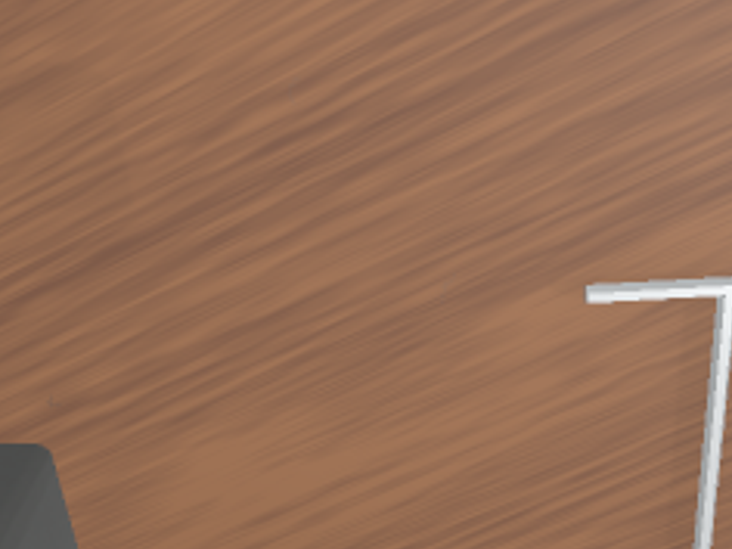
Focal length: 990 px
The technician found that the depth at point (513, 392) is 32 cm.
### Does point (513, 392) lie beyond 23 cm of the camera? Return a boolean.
true

